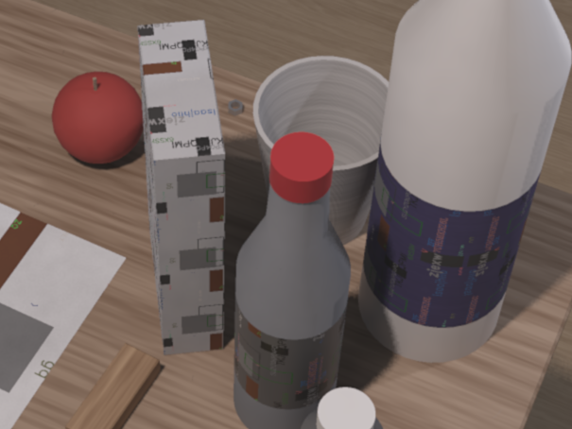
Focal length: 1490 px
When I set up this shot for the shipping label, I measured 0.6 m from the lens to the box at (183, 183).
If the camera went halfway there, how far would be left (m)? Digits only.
0.3
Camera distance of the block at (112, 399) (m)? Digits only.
0.677
